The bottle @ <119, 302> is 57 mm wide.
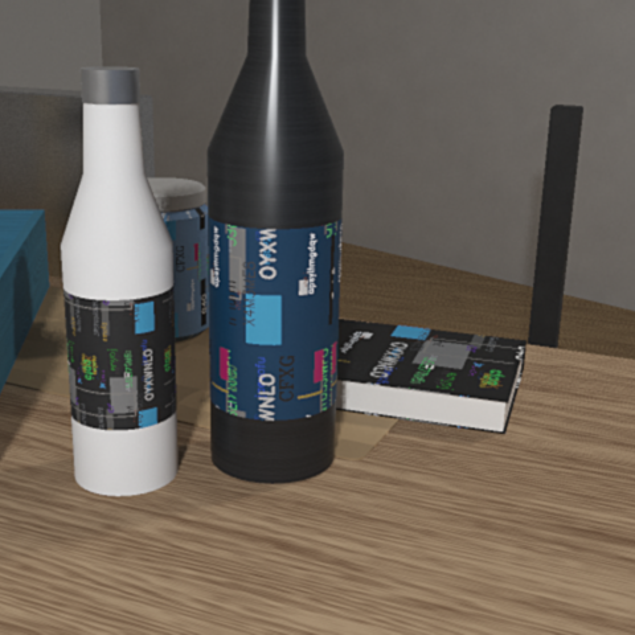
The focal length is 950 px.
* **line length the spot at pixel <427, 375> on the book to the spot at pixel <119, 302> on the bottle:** 243 mm
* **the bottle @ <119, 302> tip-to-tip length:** 233 mm
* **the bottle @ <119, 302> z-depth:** 501 mm
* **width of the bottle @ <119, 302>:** 57 mm
